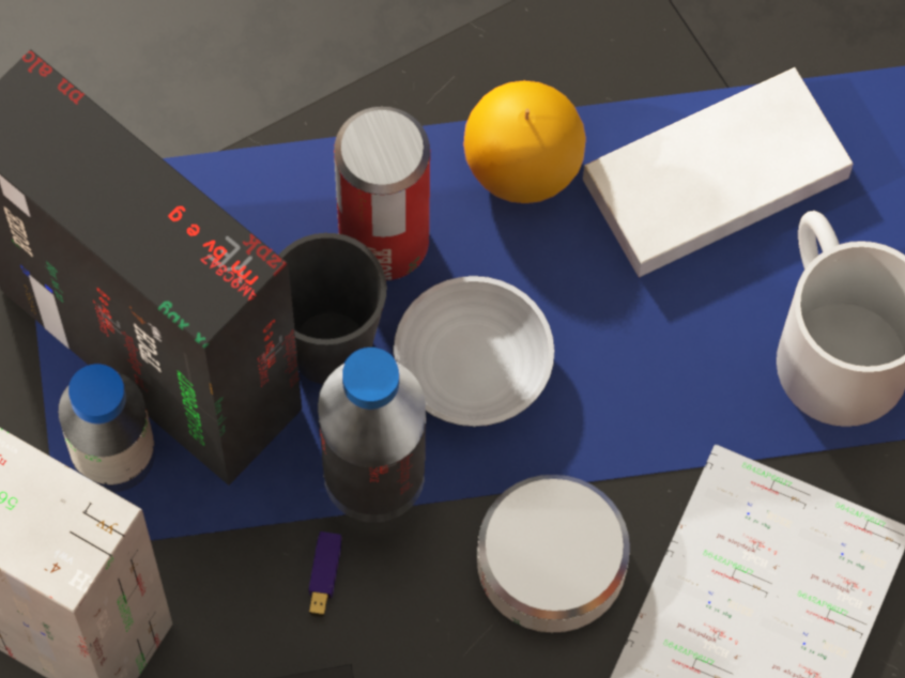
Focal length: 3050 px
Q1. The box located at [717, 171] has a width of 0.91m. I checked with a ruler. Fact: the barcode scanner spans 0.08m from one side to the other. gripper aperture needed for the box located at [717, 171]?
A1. About 0.07m, going by the photo. Is 0.91m a typo?

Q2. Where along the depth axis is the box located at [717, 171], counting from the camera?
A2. 1.8m.

